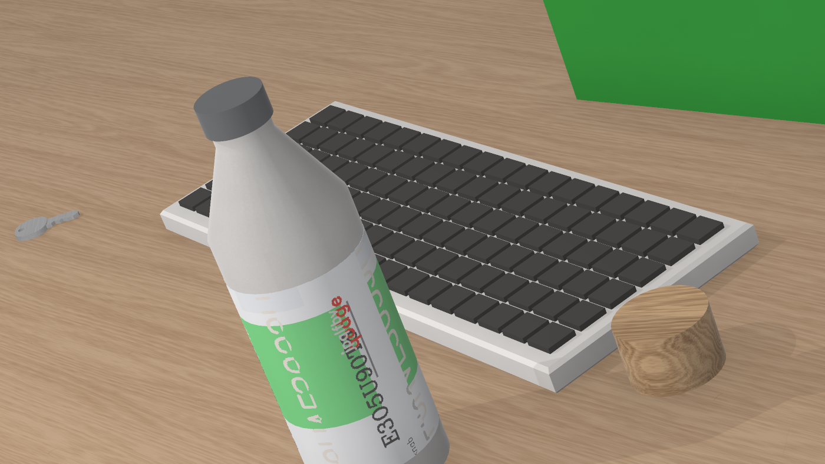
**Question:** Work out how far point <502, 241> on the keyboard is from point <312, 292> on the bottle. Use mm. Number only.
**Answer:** 202

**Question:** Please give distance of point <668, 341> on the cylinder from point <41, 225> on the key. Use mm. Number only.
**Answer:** 511

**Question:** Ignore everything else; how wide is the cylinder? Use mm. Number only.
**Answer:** 43

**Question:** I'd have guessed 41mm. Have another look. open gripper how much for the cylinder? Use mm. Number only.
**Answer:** 43

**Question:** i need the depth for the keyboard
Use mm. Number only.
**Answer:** 1148

